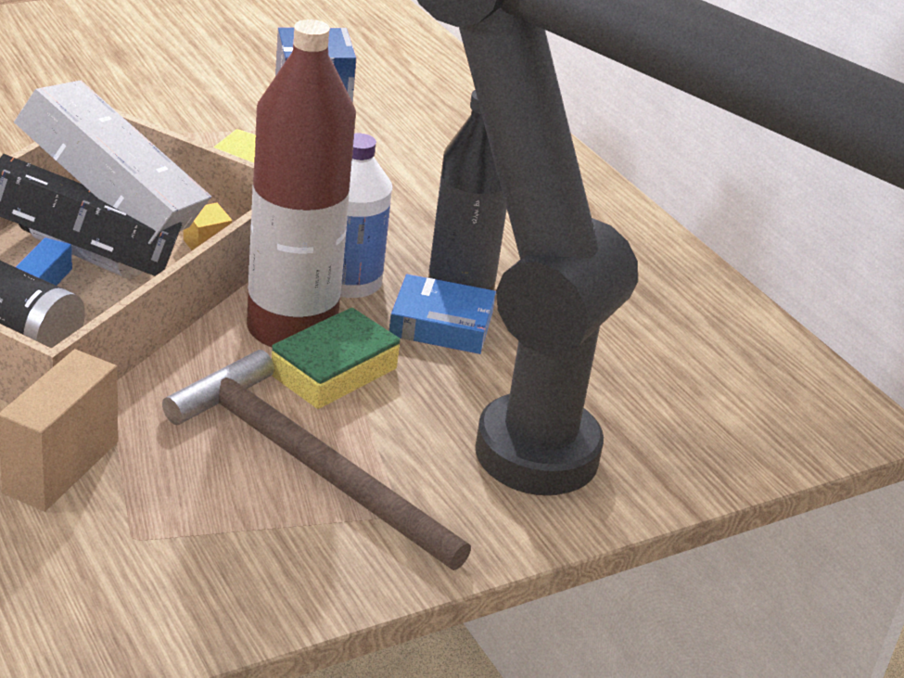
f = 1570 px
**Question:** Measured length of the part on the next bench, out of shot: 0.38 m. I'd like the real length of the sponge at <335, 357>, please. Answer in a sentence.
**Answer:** The span of the sponge at <335, 357> along its longest direction is 0.11 m.

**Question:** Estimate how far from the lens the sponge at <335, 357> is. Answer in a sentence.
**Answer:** Measured from the camera, the sponge at <335, 357> is 1.42 m away.

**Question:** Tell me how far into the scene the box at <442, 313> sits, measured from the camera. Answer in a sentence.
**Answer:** Measured from the camera, the box at <442, 313> is 1.5 m away.

